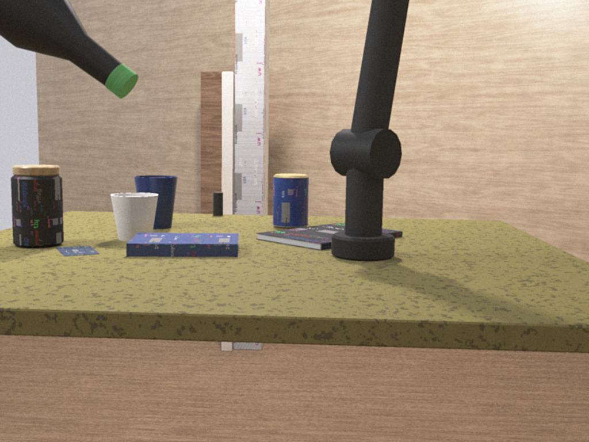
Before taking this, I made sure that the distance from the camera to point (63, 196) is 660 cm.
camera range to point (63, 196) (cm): 660
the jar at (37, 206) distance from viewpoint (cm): 125.9
